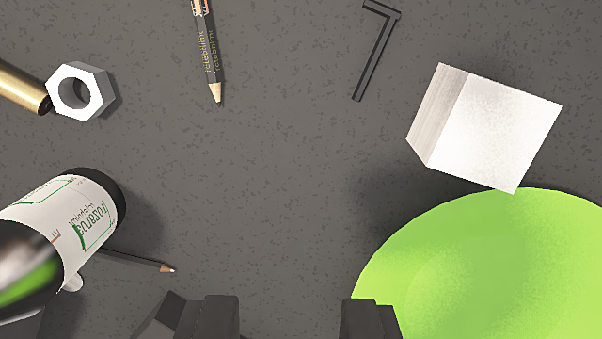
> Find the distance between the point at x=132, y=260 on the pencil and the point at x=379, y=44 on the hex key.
I get 237 millimetres.
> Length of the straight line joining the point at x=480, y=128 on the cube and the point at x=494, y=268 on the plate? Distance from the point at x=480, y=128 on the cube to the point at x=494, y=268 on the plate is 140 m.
That 140 m doesn't fit this picture. I'd estimate 140 millimetres.
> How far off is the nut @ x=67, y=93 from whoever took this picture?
I'd say 264 millimetres.
